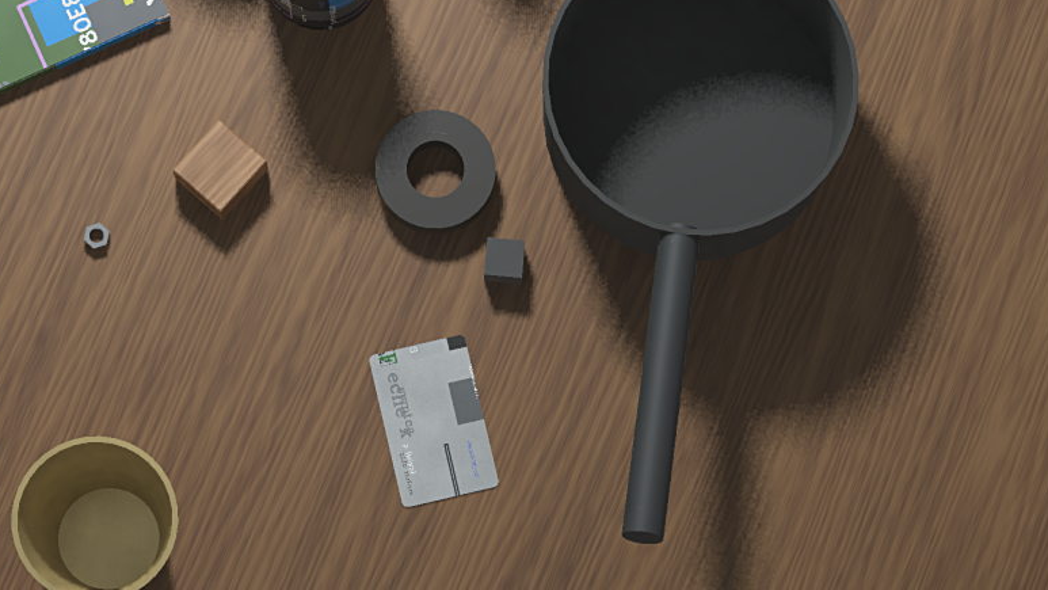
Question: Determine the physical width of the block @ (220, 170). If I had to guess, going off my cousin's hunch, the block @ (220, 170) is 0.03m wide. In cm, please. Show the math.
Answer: Depth ≈ 235.7 cm
Edges: (195, 147), (245, 192)
Size in pixels = √((245 − 195)² + (192 − 147)²) = 67 px
Focal length ≈ 4290 px
Real size = depth × size in pixels / focal length = 235.7 × 67 / 4290 = 3.7 cm
